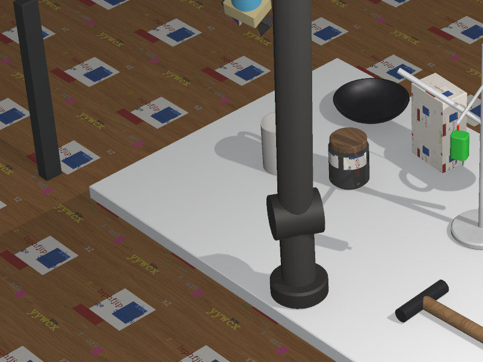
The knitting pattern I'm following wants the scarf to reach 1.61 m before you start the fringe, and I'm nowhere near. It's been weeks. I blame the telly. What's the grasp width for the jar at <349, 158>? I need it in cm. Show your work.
Distance ~ 357.8 cm
Opposite edges: (328, 158), (369, 158)
Span in the image = 369 - 328 = 41 px
Focal length ~ 1910 px
Actual span = distance * span in the image / focal length = 357.8 * 41 / 1910 = 7.7 cm
